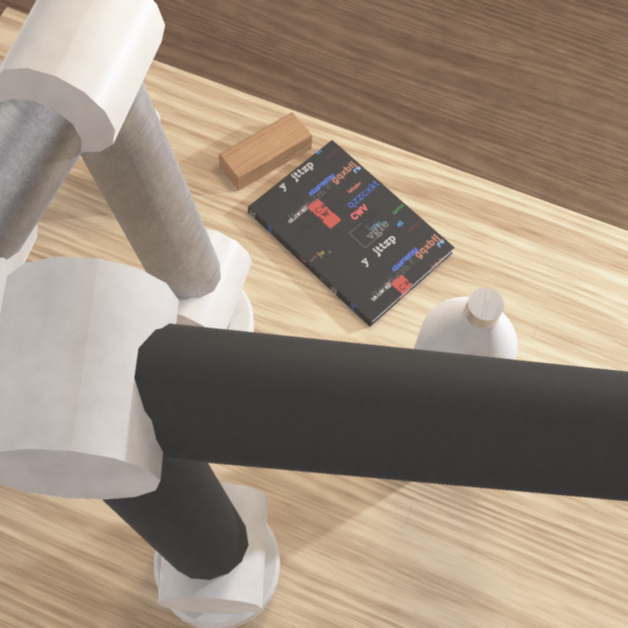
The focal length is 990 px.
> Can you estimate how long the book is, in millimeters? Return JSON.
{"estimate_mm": 209}
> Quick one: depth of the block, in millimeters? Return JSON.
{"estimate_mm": 1203}
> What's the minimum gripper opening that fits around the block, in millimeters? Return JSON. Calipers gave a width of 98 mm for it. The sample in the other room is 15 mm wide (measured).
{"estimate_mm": 98}
